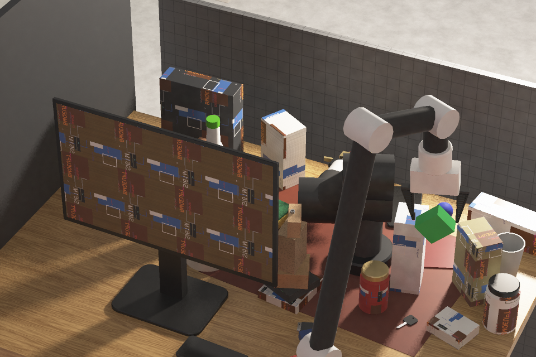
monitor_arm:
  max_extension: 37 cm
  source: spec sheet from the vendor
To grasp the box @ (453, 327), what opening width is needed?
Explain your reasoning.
Distance from the camera ≈ 333.0 cm
Edge pixels: (434, 316), (471, 339)
Apparent span = √((471 - 434)² + (339 - 316)²) = 44 px
Focal length ≈ 1560 px
Actual span = distance from the camera · apparent span / focal length = 333.0 · 44 / 1560 = 9.4 cm
